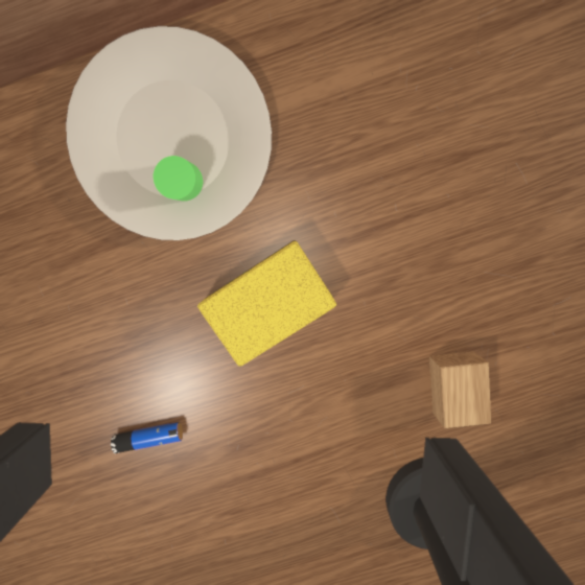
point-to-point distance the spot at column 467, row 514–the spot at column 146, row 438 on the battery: 38.1 cm.
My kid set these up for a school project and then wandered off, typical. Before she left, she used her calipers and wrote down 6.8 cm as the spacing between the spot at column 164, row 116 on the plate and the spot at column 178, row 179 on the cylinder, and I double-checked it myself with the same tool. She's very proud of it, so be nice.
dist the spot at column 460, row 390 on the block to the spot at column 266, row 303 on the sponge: 18.7 cm.
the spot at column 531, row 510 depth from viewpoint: 45 cm.
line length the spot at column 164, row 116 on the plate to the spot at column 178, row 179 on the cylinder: 6.8 cm.
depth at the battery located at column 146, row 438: 42 cm.
